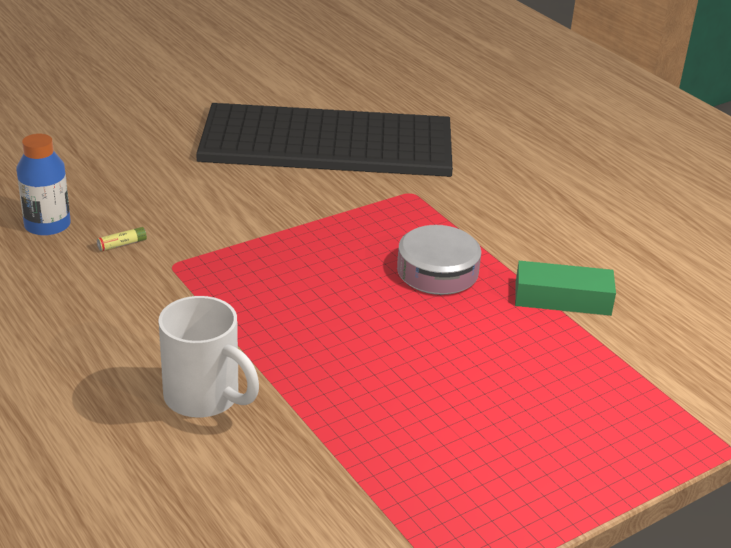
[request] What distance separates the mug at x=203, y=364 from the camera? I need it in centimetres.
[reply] 102.1 cm
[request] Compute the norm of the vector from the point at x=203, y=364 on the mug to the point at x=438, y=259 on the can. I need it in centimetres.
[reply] 29.8 cm
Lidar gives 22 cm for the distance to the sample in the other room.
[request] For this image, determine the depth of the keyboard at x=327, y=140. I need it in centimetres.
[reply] 144.3 cm
